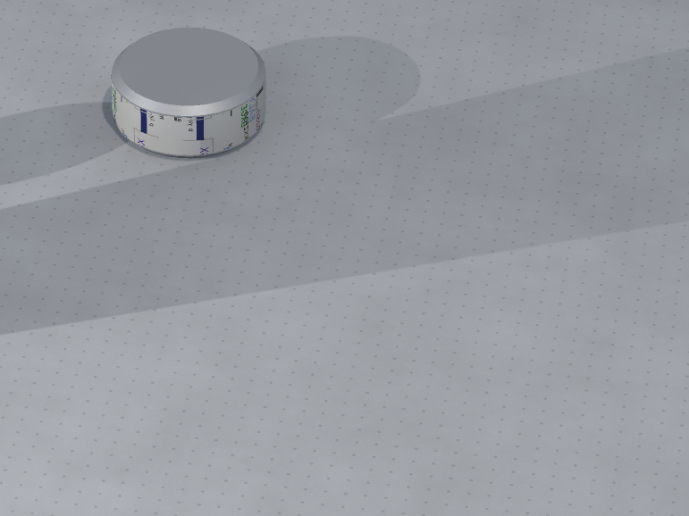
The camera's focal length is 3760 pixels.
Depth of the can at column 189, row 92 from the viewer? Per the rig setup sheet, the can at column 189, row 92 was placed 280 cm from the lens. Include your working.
Distance ~ 280.0 cm, as given
There's nothing to calculate: the depth is 280.0 cm.
